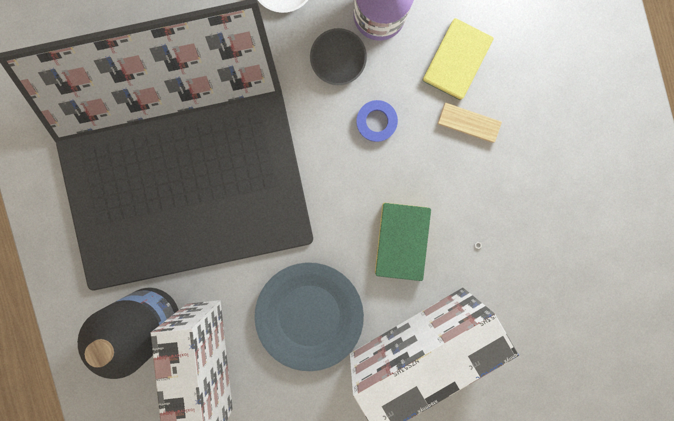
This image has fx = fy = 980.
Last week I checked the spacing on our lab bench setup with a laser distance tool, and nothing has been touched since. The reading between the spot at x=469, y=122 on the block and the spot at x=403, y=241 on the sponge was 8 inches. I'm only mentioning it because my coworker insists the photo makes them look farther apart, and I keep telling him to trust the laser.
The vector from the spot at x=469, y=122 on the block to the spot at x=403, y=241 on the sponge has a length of 8 inches.
